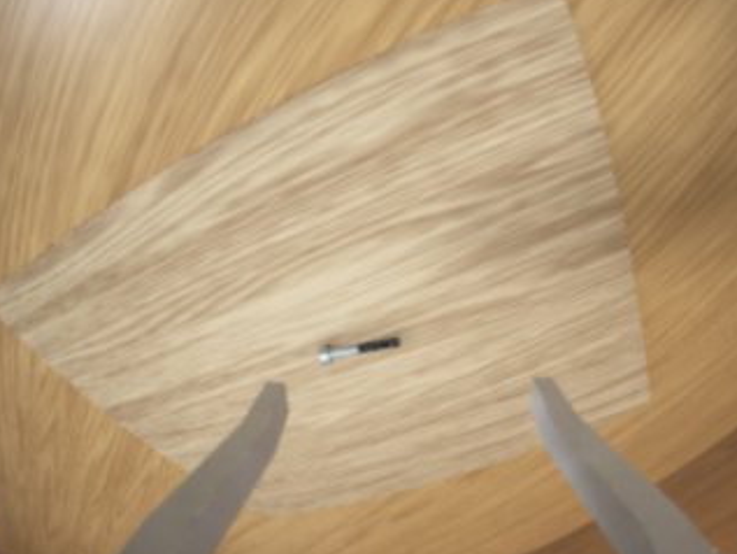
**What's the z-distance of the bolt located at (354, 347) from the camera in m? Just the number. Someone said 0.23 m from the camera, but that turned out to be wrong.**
0.258

